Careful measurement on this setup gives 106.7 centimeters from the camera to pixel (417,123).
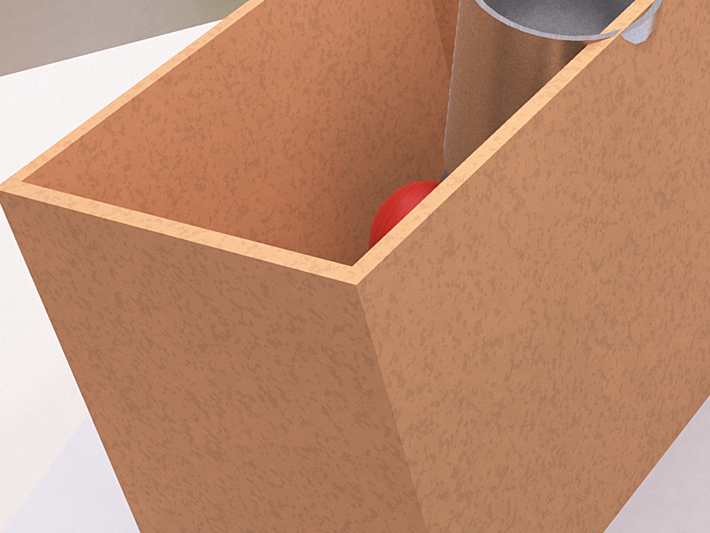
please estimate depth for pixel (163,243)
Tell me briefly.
The range from the camera to pixel (163,243) is 75 centimeters.
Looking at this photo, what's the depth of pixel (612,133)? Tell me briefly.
The camera is separated from pixel (612,133) by 81.4 centimeters.
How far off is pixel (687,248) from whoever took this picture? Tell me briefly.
Pixel (687,248) is at a depth of 90.2 centimeters.
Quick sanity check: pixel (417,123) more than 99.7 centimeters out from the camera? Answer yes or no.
Yes.
